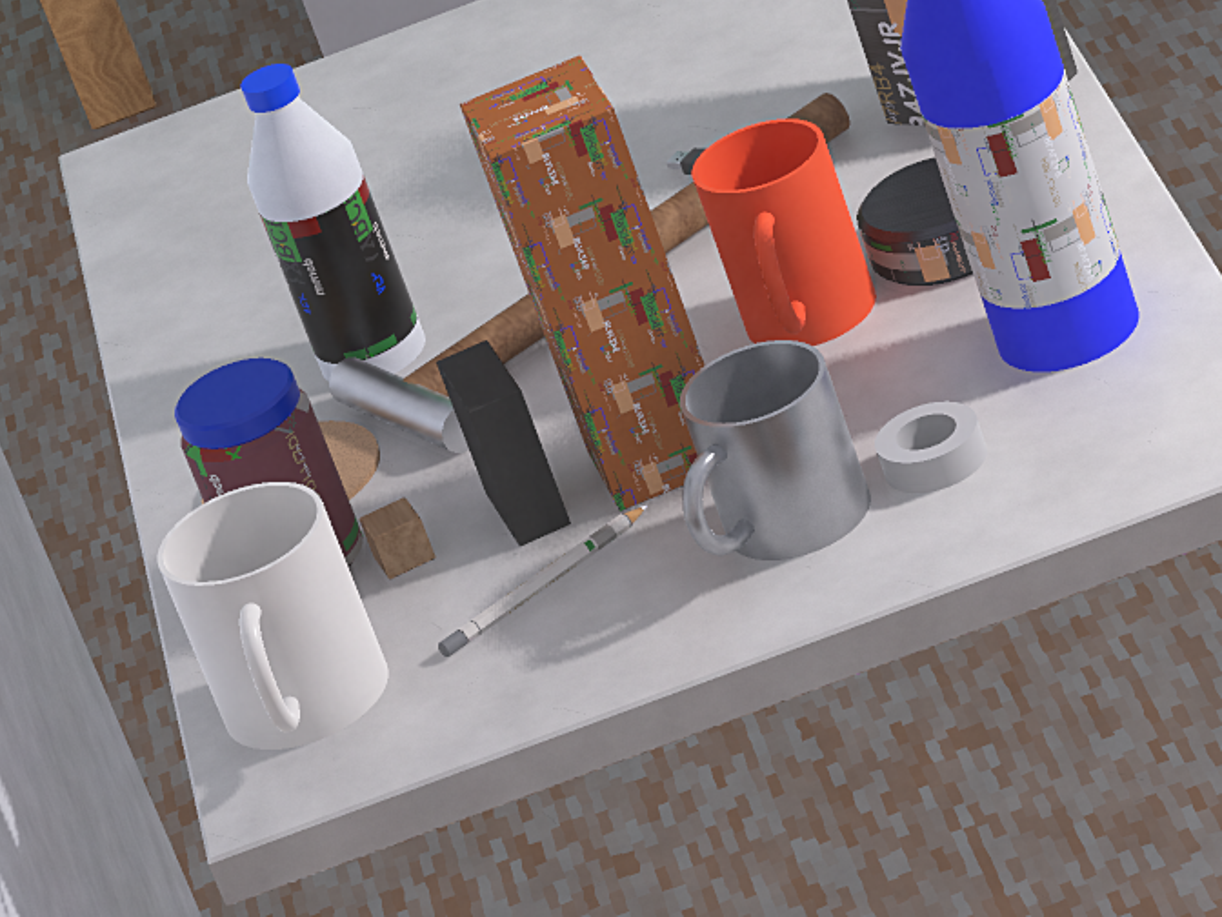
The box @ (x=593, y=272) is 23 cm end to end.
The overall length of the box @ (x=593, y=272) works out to 23 cm.
